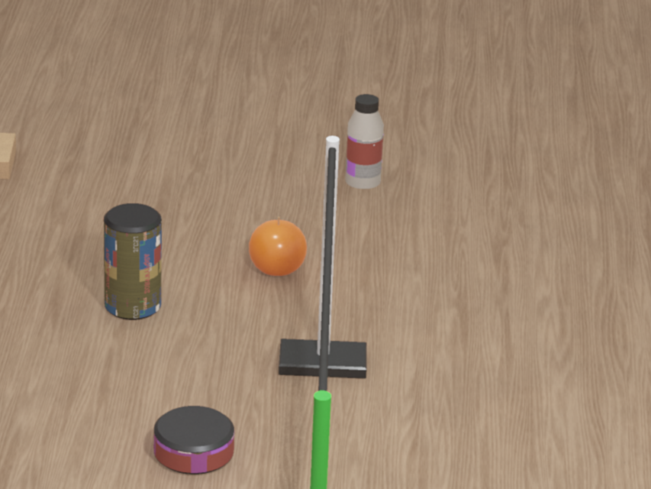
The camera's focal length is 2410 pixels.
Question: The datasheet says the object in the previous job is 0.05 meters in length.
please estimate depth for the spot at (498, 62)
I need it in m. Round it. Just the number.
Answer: 3.4

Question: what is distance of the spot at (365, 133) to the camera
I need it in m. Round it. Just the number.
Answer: 3

